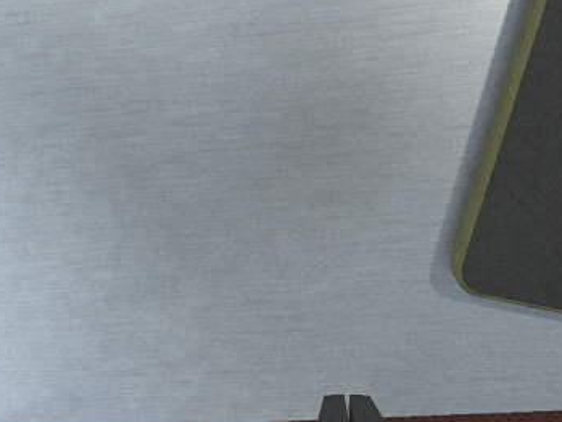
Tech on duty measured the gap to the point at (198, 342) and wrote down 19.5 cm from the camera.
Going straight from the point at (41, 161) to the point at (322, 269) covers 10.2 cm.
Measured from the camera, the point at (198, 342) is 19.5 cm away.
